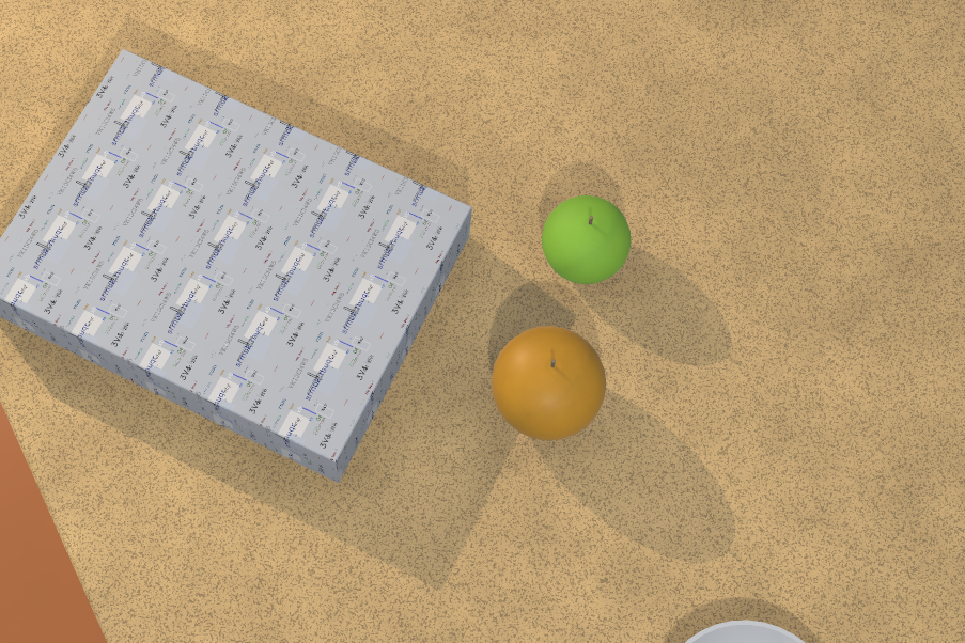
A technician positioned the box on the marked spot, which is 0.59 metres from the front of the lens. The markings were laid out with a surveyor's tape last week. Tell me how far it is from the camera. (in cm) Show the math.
Depth ≈ 59.0 cm (your figure)
There's nothing to calculate: the depth is 59.0 cm.
